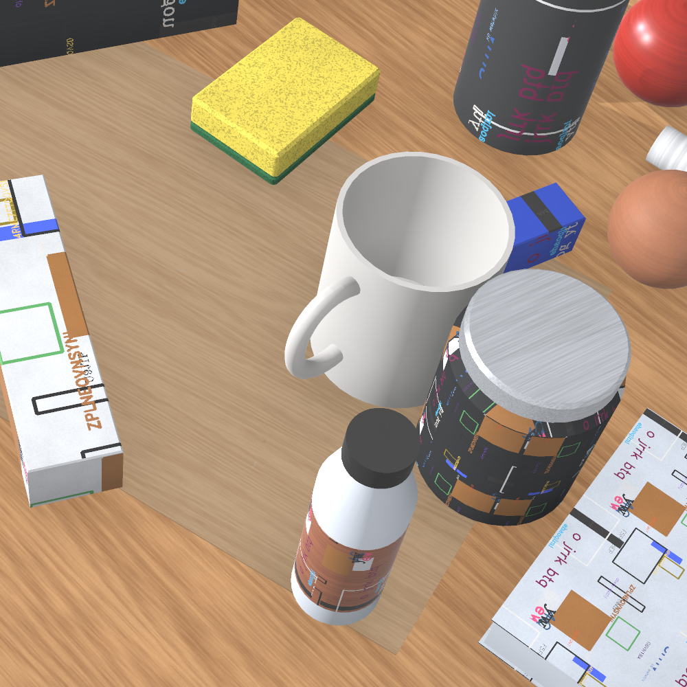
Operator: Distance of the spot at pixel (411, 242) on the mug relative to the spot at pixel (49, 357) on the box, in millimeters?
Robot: Just about 202 mm.
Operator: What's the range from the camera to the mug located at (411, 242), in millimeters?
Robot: Approximately 732 mm.
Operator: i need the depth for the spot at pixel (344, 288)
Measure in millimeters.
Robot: The spot at pixel (344, 288) sits about 640 mm away.
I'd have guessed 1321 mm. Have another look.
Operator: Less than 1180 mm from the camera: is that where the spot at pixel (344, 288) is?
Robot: Yep.
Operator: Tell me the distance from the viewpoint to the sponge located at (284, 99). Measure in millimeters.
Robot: Estimated at 791 mm.
